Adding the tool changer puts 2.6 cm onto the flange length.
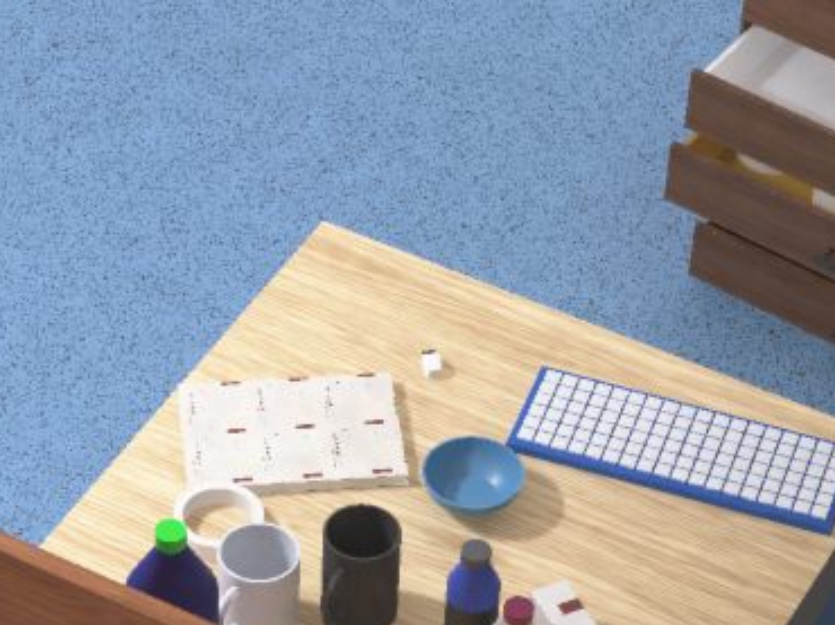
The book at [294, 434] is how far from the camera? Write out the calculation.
True size ≈ 23.0 cm
Opposite edges: (183, 442), (397, 429)
Size in the image = √((397 - 183)² + (442 - 429)²) = 214 px
Focal length ≈ 3330 px
Depth = focal length × true size / size in the image = 3330 × 23.0 / 214 = 357.9 cm
